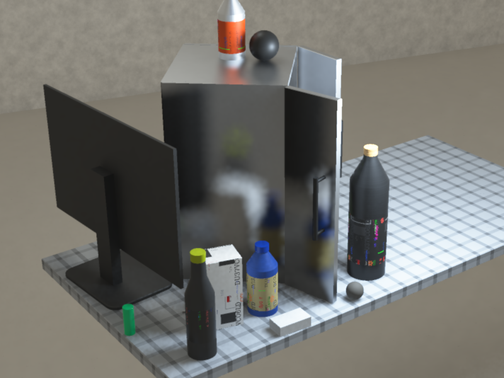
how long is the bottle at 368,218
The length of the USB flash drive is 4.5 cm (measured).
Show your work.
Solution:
Distance: about 217.5 cm
Endpoints: (366, 280), (370, 144)
Span in pixels = sqrt((370 - 366)^2 + (280 - 144)^2) = 136 px
Focal length: about 980 px
Actual span = distance * span in pixels / focal length = 217.5 * 136 / 980 = 30.2 cm
